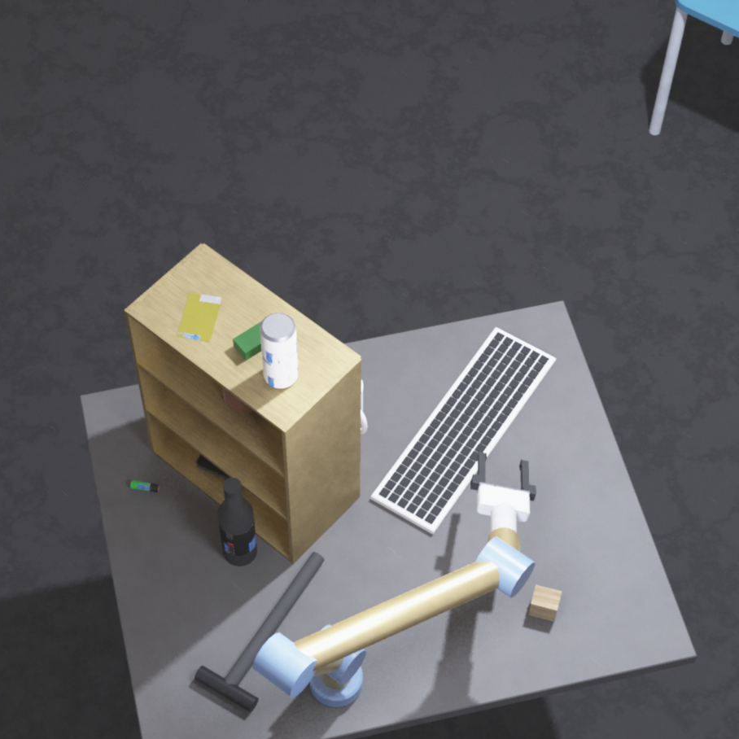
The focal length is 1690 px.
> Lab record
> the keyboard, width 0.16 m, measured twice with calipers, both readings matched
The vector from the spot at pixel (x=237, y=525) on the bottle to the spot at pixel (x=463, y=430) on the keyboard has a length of 0.61 m.
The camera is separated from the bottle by 3.48 m.
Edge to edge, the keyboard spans 0.16 m.
